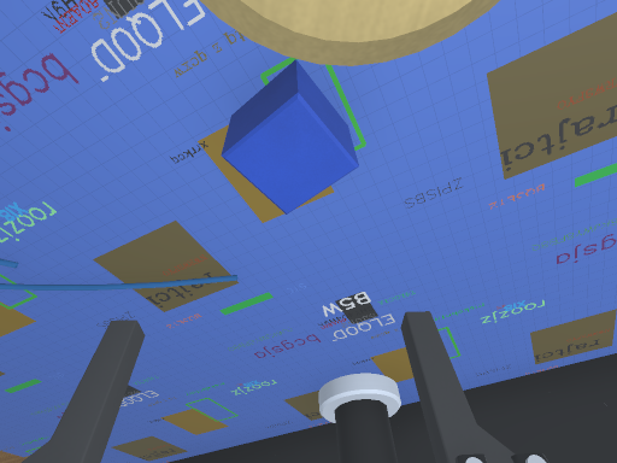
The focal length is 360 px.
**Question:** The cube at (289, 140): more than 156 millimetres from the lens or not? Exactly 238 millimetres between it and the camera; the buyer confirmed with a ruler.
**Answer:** yes

